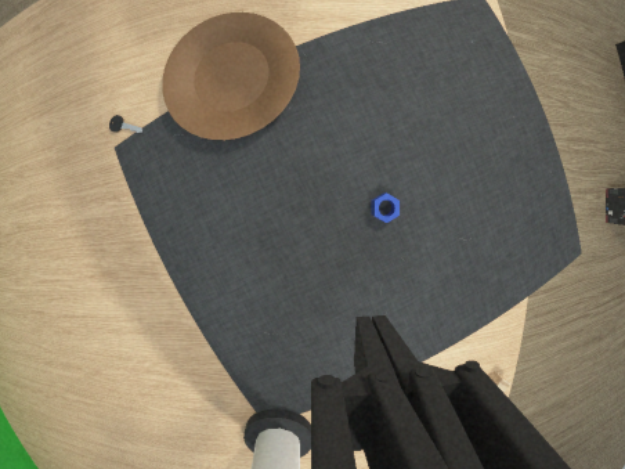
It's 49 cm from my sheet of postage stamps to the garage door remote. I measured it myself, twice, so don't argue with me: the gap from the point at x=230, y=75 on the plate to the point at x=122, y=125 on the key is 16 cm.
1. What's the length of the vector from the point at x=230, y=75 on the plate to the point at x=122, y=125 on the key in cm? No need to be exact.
16
